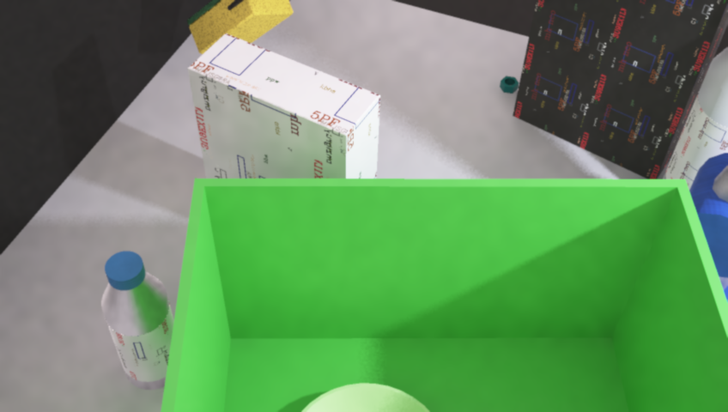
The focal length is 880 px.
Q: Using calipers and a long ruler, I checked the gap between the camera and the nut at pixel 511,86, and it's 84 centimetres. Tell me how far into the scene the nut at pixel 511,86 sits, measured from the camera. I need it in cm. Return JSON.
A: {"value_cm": 84}
